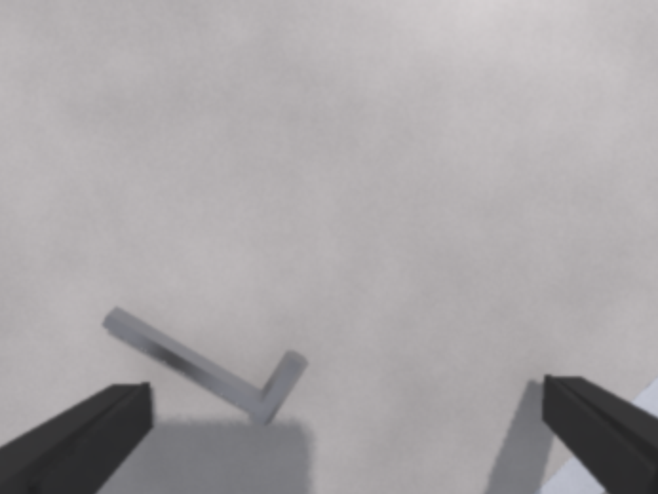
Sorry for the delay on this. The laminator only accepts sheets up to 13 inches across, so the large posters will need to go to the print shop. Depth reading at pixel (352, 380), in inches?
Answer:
4.7
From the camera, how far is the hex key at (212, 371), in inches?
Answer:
4.5
